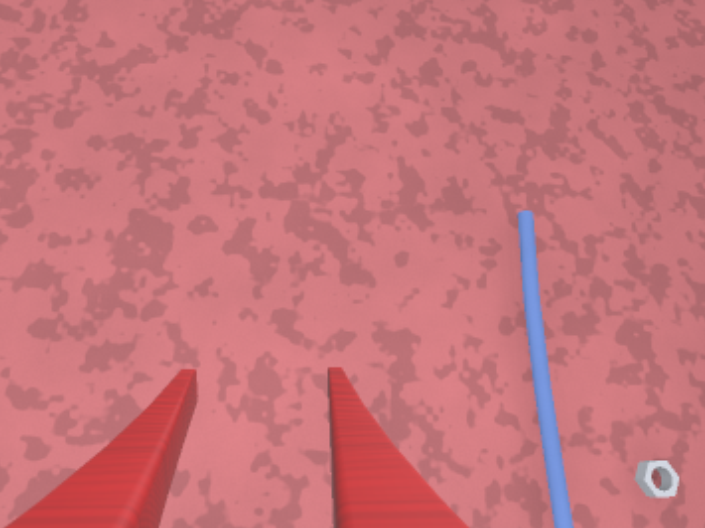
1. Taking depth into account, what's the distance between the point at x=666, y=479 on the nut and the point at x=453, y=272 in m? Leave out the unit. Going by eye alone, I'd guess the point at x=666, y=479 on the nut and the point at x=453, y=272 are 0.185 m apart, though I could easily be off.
0.114
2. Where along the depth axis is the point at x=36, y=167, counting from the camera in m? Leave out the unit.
0.253
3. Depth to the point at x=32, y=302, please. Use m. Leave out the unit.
0.238
